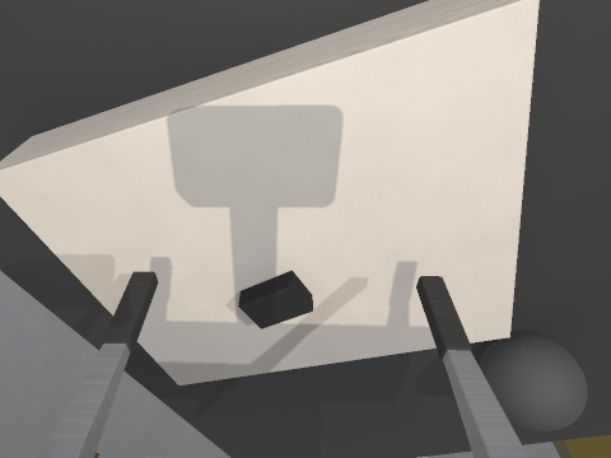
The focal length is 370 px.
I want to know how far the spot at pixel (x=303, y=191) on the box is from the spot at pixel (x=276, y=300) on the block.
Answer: 57 mm
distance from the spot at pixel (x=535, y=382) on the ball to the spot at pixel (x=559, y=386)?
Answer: 13 mm
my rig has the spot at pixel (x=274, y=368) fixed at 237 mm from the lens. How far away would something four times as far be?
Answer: 948 mm
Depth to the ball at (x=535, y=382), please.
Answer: 238 mm
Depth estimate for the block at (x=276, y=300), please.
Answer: 178 mm
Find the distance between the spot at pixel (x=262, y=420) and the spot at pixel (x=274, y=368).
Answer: 167 mm
